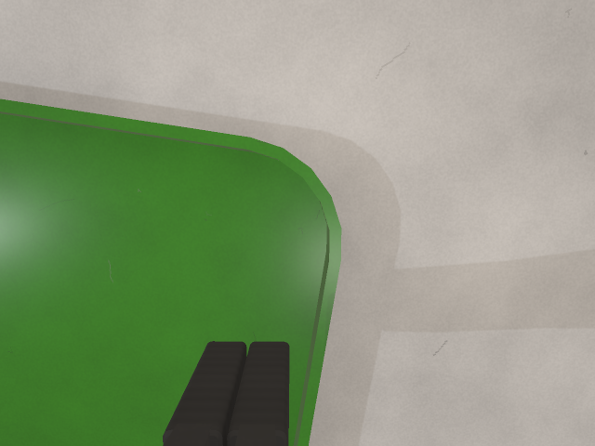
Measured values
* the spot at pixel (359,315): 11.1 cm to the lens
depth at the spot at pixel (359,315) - 11.1 cm
